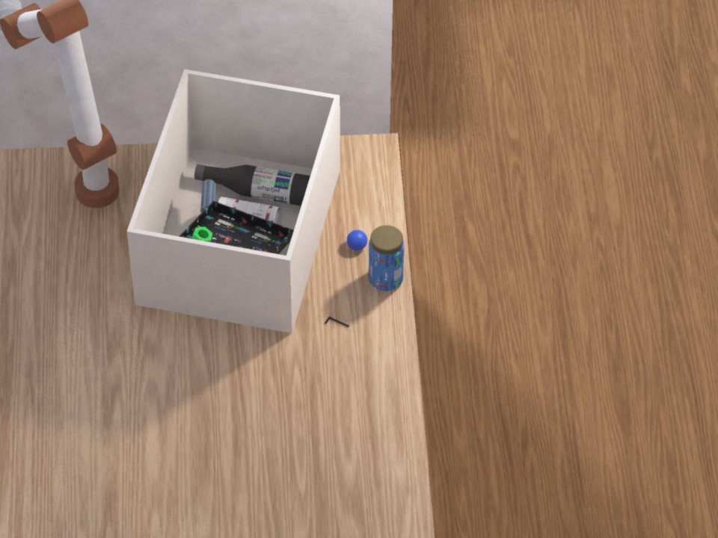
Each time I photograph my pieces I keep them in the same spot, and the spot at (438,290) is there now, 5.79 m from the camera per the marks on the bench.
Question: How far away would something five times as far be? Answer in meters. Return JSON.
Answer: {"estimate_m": 28.95}

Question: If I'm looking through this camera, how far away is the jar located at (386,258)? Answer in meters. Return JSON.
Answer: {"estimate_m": 4.6}

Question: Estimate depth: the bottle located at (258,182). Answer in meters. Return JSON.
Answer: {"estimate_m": 4.77}

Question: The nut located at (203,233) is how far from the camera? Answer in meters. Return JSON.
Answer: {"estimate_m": 4.59}

